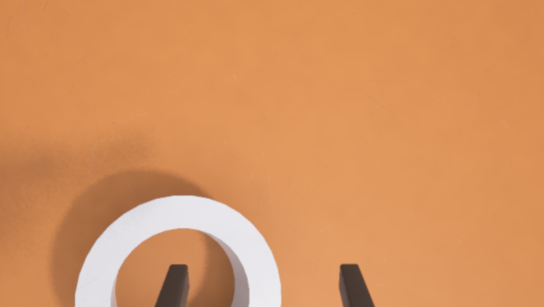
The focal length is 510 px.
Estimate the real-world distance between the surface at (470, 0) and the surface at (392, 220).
18.8 cm
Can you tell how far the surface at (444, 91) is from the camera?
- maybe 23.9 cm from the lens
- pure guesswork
39.2 cm
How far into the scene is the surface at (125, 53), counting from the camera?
33.6 cm
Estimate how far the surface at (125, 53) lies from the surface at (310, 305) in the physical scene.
21 cm
